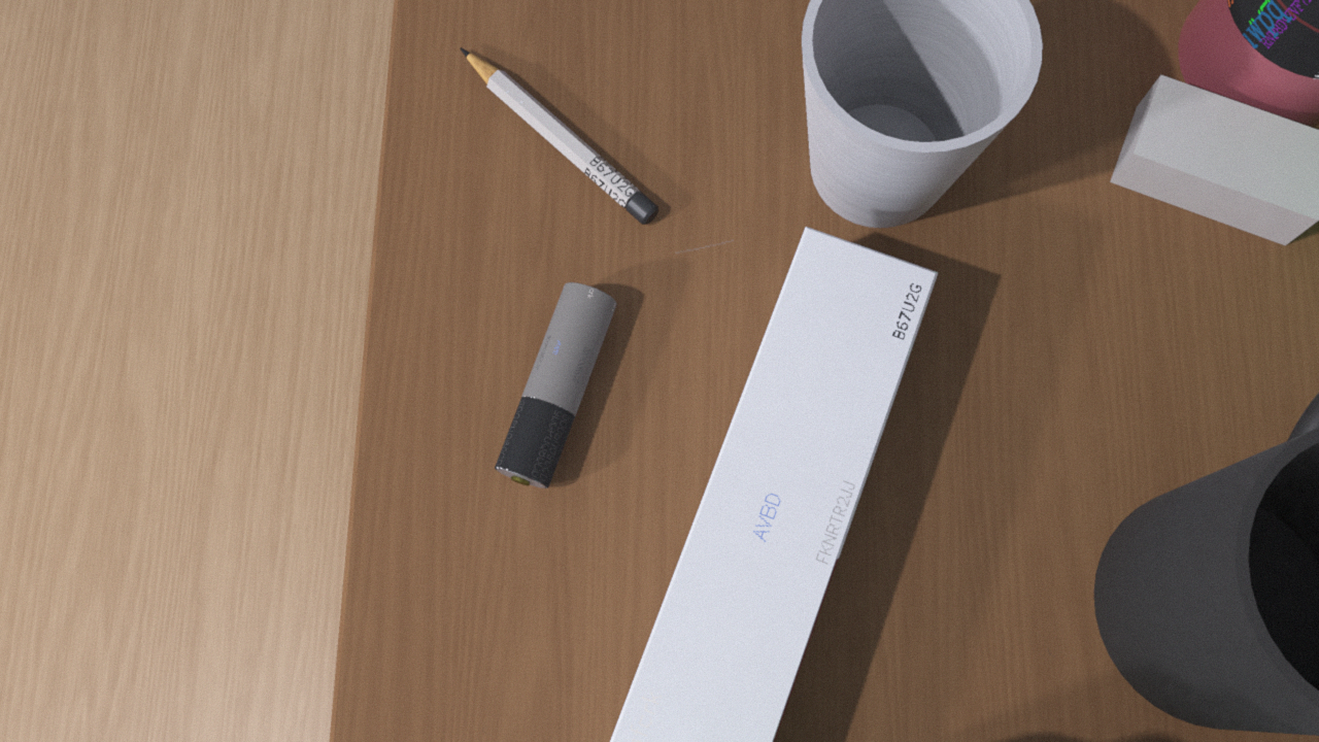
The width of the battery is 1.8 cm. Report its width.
1.8 cm.
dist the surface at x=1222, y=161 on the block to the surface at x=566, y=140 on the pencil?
Around 21.6 cm.
